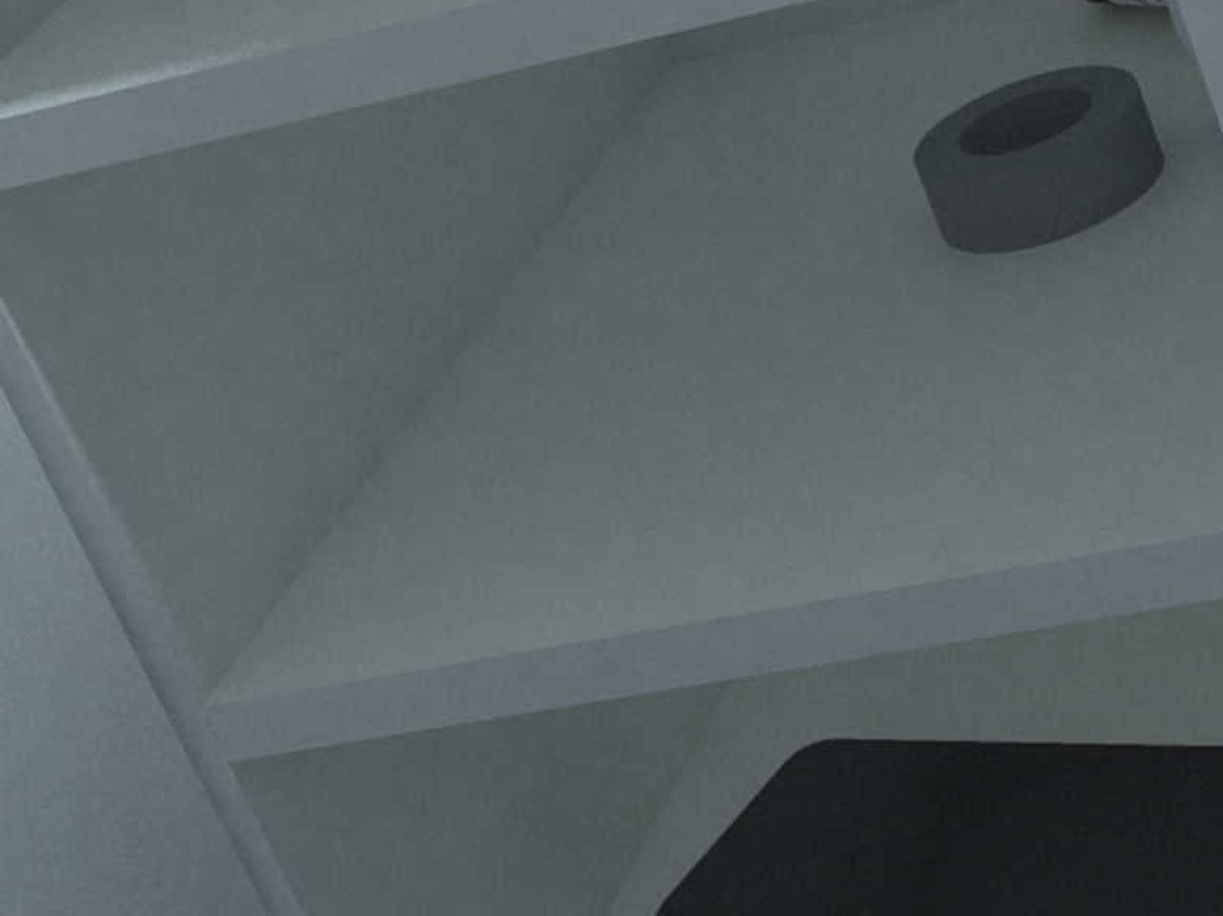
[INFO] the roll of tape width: 0.052 metres
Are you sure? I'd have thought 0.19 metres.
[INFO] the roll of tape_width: 0.052 metres
